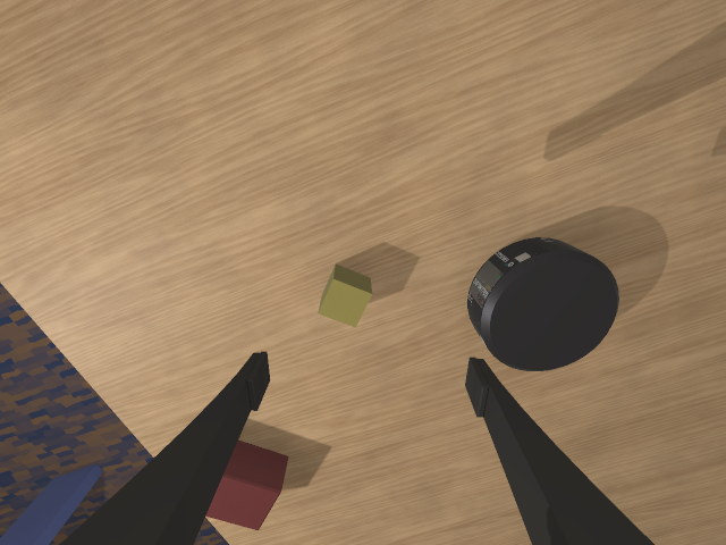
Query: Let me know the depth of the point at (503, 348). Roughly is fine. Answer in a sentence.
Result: The camera sees the point at (503, 348) at a depth of 21 cm.
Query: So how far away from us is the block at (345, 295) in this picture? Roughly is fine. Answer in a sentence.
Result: The range from the camera to the block at (345, 295) is 21 cm.
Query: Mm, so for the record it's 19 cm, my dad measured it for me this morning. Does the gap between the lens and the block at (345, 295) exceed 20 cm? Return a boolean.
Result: False
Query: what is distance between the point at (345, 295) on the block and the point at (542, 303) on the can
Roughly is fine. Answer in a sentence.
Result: Measured in 3D, the distance from the point at (345, 295) on the block to the point at (542, 303) on the can is 11 cm.
